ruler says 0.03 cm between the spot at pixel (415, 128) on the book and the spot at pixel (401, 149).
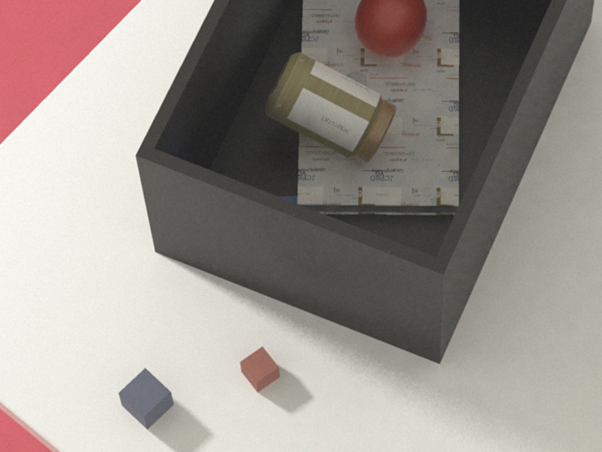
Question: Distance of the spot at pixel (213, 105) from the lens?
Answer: 2.61 m

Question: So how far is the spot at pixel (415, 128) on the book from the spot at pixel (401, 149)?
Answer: 0.03 cm can't be right. It looks like about 0.03 m.

